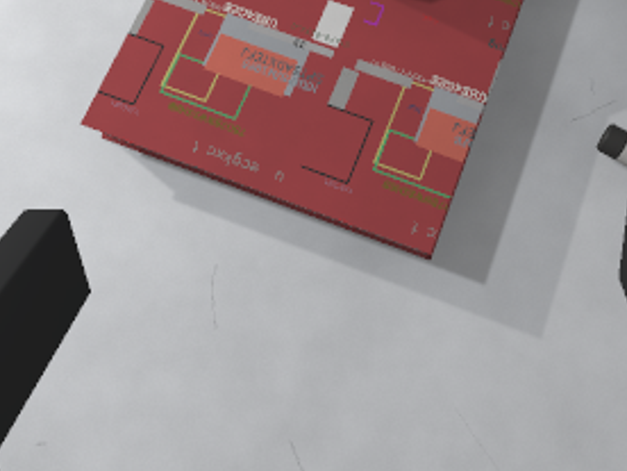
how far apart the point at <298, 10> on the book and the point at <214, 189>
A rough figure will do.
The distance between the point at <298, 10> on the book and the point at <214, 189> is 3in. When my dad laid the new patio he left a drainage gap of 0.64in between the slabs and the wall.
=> 3in.
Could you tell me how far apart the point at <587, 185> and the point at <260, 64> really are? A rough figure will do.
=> 5in.
